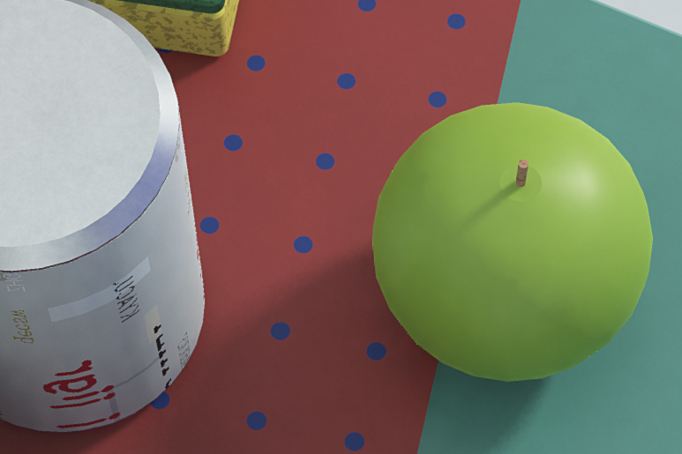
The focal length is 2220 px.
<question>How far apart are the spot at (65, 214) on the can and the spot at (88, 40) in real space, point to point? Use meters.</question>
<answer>0.045 m</answer>
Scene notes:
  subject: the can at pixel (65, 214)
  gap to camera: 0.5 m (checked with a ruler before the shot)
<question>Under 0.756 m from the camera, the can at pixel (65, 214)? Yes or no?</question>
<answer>yes</answer>
